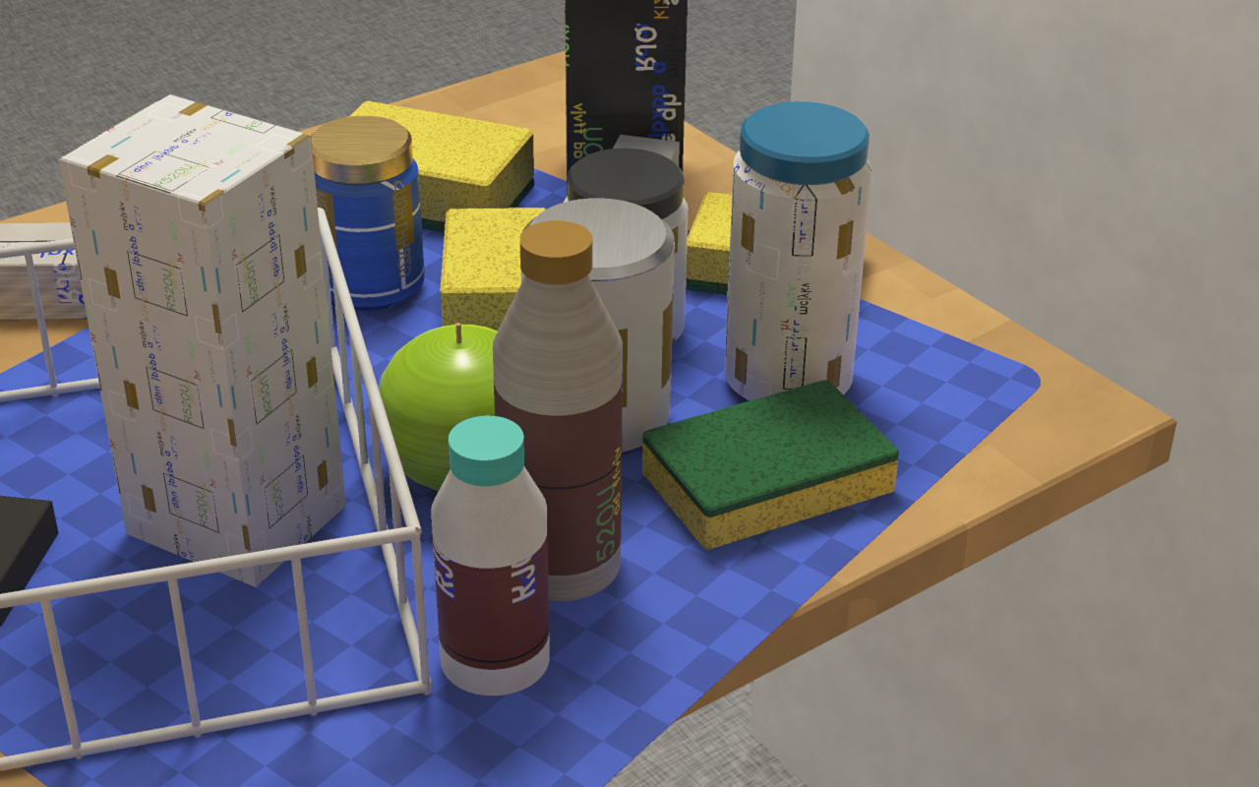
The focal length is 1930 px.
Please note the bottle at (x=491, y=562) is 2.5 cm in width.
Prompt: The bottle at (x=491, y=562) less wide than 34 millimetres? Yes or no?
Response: yes

